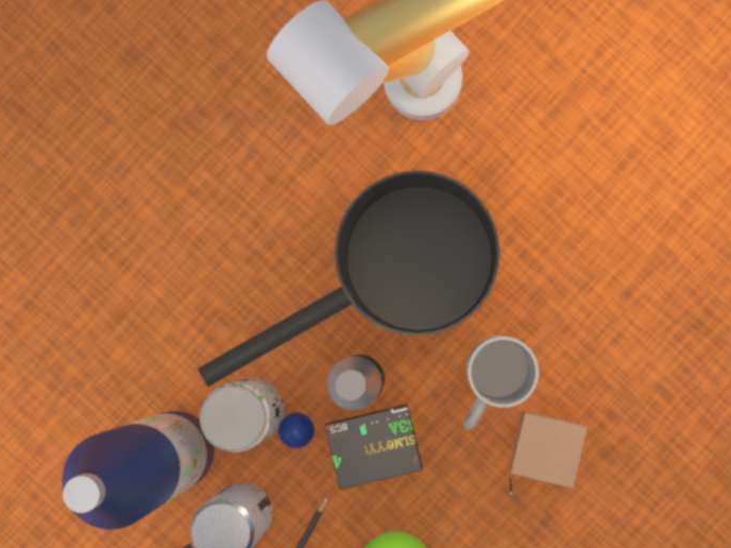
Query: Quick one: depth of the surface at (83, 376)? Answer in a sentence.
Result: The surface at (83, 376) has a depth from the camera of 48.3 inches.
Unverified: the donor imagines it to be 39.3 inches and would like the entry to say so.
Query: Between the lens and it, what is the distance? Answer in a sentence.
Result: Along the camera's viewing axis, the surface at (83, 376) is 48.3 inches out.
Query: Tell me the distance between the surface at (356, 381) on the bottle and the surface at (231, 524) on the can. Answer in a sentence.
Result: Between the surface at (356, 381) on the bottle and the surface at (231, 524) on the can, the distance is 7.5 inches.
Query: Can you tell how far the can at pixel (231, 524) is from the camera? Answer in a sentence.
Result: Seen from the camera, the can at pixel (231, 524) lies at a depth of 42.7 inches.
